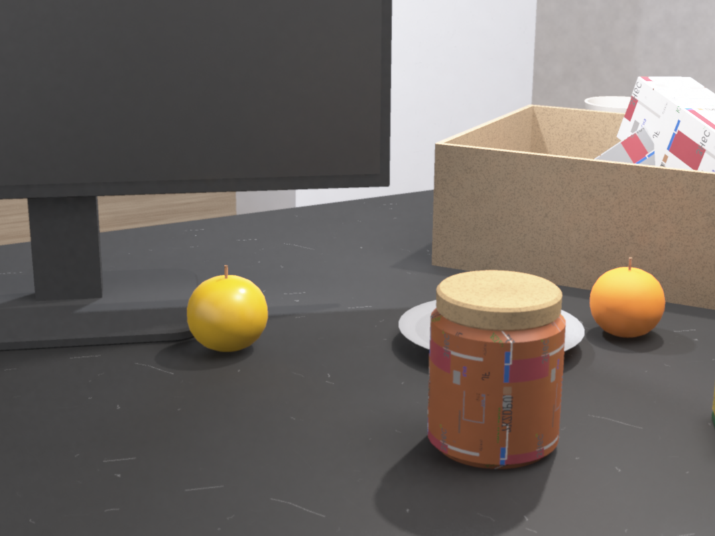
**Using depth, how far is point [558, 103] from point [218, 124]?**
approximately 137.6 inches

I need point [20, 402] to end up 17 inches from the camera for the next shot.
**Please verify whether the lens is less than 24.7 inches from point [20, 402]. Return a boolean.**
false

